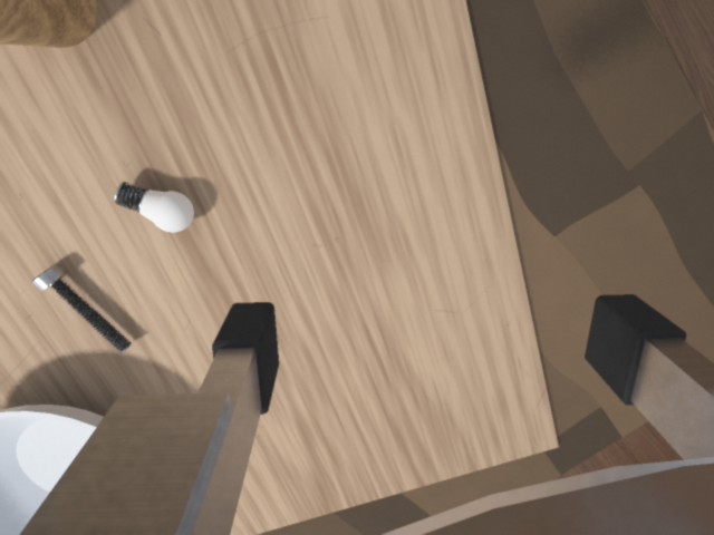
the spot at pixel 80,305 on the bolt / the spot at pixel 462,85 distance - 0.217 m
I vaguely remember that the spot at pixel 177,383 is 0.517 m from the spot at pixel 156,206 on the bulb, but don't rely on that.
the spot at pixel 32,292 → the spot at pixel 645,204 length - 0.325 m
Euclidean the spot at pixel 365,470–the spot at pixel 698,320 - 0.224 m
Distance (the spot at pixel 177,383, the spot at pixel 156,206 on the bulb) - 0.113 m
